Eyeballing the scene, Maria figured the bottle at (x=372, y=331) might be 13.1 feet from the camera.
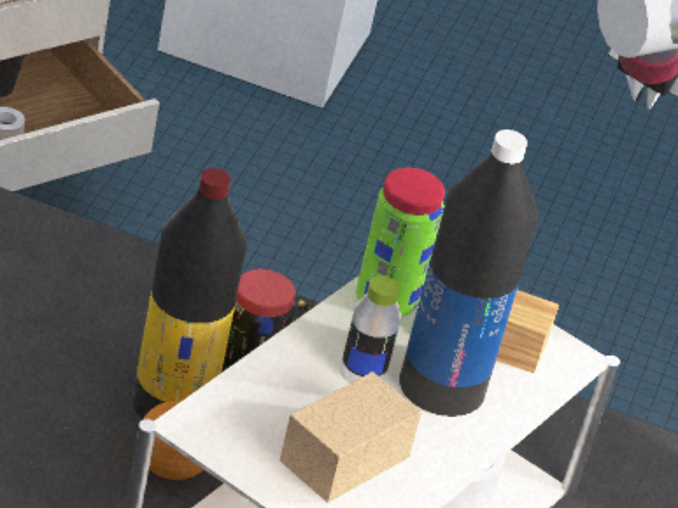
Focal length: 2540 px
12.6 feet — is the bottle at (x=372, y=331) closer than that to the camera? Yes.
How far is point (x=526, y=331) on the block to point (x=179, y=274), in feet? 1.2
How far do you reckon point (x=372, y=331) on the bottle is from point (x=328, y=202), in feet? 5.4
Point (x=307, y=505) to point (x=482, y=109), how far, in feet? 6.8
